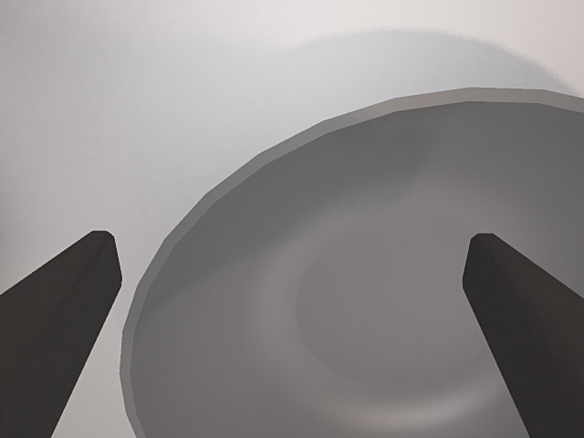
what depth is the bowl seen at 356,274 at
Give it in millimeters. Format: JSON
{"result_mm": 181}
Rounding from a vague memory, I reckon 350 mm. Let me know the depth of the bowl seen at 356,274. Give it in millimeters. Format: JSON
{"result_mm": 181}
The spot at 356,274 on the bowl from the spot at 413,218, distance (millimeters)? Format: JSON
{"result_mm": 29}
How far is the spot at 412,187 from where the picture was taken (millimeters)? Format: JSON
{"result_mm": 164}
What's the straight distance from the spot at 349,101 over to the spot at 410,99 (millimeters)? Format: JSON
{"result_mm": 48}
